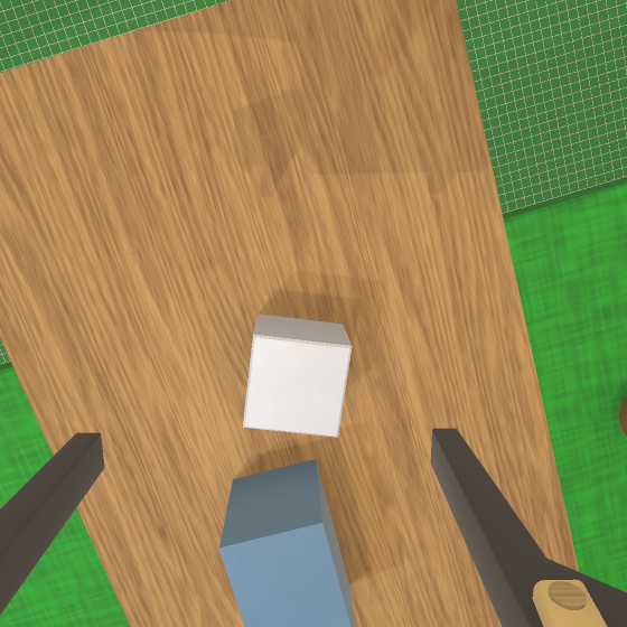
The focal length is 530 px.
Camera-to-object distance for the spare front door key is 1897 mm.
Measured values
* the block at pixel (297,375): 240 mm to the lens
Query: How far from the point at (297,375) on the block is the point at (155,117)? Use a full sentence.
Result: The 3D distance between the point at (297,375) on the block and the point at (155,117) comes to 143 mm.
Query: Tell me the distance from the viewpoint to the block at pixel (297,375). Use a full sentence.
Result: The camera depth at the block at pixel (297,375) is 240 mm.
